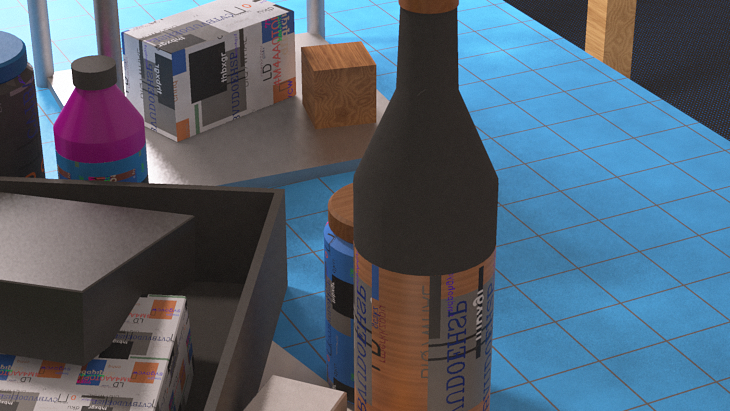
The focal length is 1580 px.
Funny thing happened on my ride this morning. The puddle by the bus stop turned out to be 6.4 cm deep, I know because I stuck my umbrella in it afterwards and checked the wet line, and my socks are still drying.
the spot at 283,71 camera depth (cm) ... 132.9
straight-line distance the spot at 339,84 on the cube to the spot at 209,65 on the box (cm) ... 10.5
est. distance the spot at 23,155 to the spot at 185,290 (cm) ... 15.2
